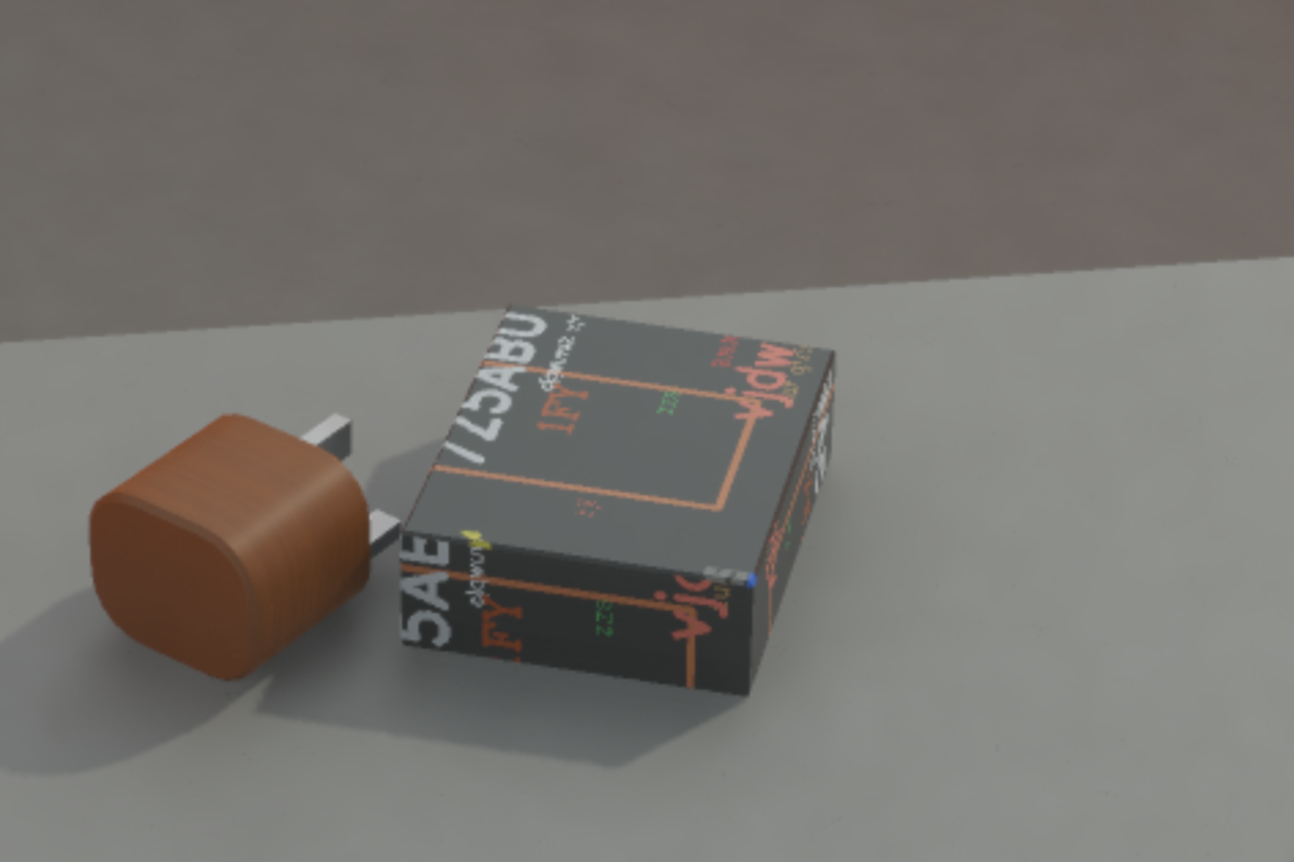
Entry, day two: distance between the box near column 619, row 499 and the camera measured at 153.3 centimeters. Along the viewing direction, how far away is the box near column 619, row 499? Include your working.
Distance from the camera = 153.3 cm, as given
So the depth is 153.3 cm.
